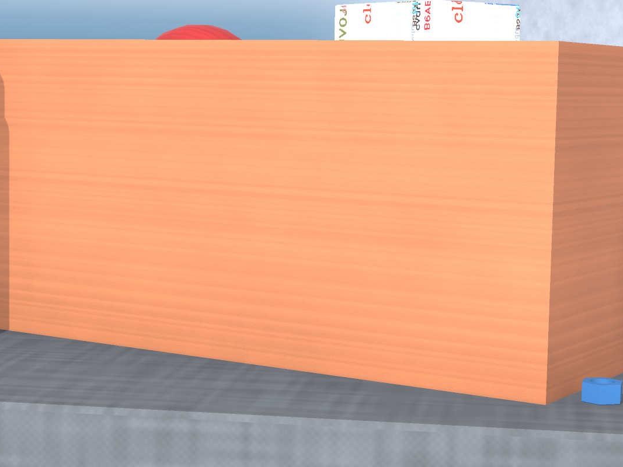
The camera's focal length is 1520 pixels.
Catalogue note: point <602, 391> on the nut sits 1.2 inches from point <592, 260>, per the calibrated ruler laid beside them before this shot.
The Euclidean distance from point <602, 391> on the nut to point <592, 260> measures 1.2 inches.
